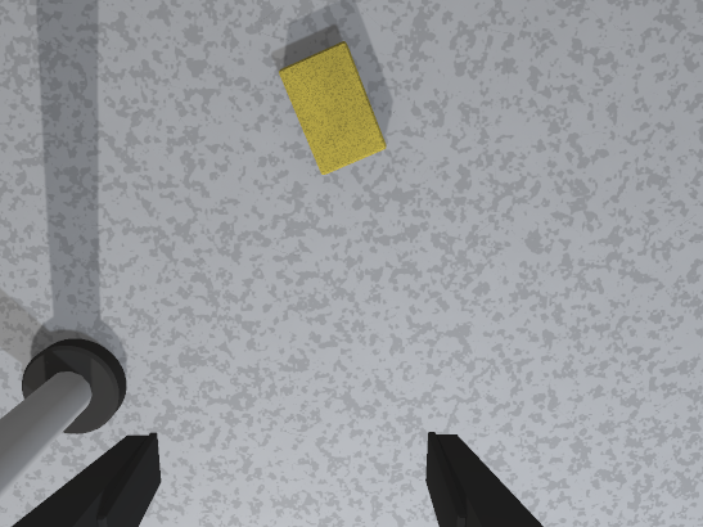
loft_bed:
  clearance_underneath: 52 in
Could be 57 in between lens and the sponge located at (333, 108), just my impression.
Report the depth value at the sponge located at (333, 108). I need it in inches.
15
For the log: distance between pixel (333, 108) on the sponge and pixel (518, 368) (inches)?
11.9
